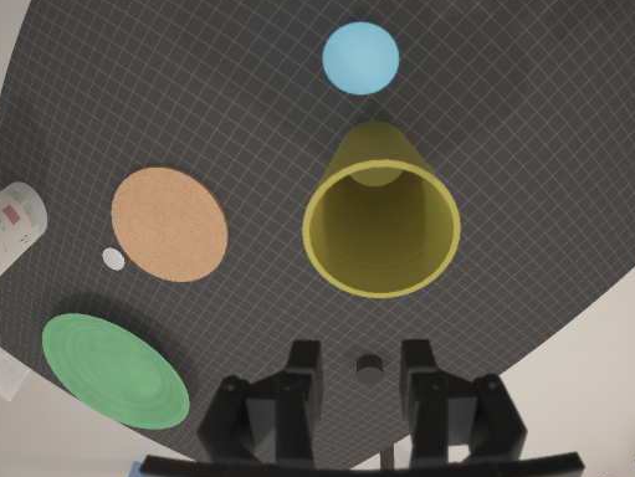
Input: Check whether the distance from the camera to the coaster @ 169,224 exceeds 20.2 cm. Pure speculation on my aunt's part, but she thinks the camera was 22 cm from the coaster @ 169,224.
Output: yes
